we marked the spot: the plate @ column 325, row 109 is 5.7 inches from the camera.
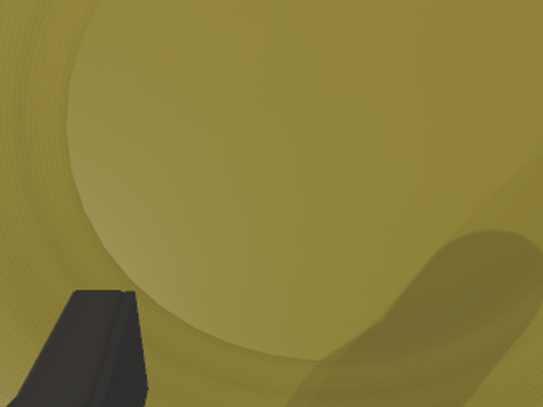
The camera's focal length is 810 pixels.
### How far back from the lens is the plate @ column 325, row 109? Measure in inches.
5.7 inches

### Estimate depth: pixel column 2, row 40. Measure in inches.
5.2 inches

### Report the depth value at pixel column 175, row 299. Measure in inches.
6.5 inches

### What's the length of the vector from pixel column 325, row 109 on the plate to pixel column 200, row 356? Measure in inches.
2.4 inches

